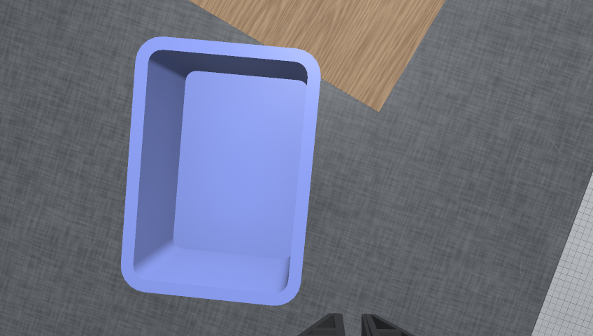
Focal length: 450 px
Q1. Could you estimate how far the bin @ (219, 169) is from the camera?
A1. 13.4 inches

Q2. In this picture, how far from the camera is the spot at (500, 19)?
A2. 13 inches

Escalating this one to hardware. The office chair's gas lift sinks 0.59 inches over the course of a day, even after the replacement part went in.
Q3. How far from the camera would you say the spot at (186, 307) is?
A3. 13.8 inches

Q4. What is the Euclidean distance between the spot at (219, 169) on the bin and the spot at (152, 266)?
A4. 3.5 inches

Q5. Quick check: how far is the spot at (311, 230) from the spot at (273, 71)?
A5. 4.9 inches

